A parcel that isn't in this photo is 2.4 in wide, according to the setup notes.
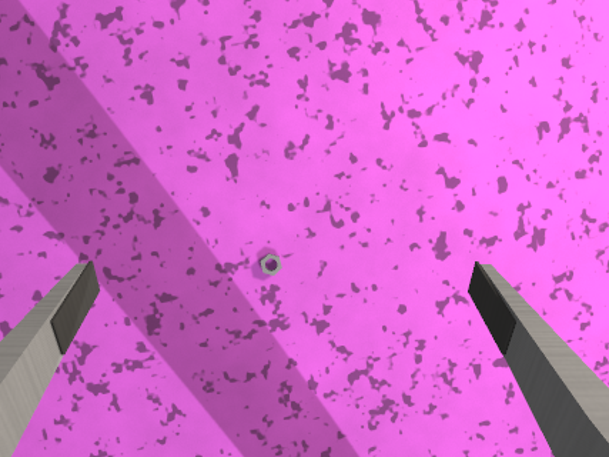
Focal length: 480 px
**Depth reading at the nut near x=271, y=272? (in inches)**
Around 12.3 in.

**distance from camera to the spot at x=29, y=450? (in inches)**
Around 12.1 in.

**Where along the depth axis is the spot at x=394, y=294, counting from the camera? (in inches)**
Around 12.9 in.

